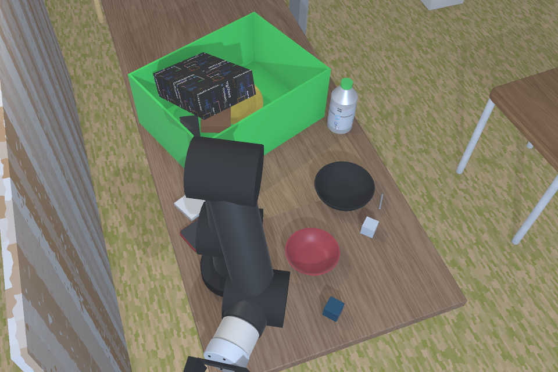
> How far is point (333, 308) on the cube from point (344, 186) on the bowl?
0.345 metres.
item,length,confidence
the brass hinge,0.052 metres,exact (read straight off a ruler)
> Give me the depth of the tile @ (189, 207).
1.319 metres.
